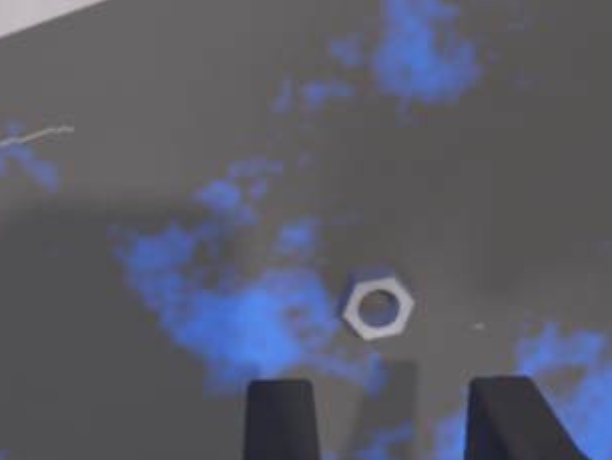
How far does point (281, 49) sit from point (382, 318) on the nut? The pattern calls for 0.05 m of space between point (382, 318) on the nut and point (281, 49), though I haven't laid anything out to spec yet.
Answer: 0.06 m
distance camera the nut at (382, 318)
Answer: 0.149 m
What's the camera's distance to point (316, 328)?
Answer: 0.153 m
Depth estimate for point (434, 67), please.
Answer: 0.133 m
